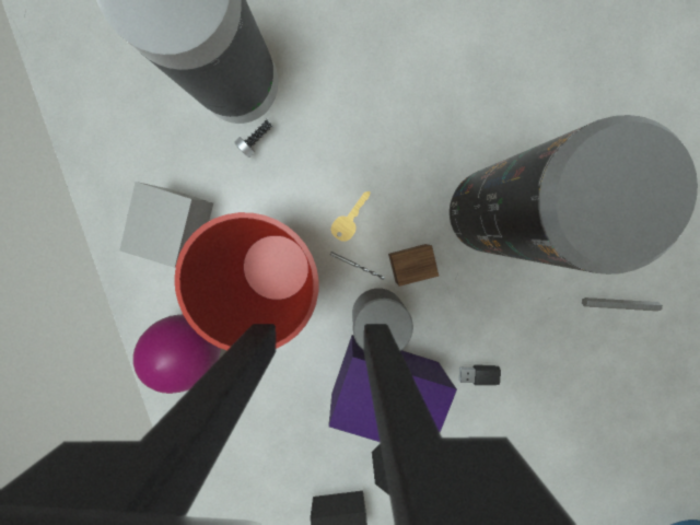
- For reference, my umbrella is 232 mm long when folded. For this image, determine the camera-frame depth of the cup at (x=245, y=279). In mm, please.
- About 243 mm.
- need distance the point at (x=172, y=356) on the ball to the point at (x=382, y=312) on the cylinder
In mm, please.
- I'd say 144 mm.
